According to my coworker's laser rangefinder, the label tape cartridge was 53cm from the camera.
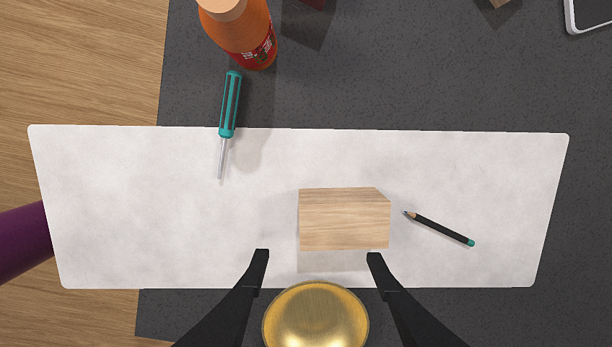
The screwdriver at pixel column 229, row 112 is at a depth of 25cm.
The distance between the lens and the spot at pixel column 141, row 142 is 27cm.
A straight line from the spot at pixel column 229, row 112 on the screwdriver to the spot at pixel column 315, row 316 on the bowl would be 28cm long.
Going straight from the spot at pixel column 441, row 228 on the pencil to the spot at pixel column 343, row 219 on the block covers 14cm.
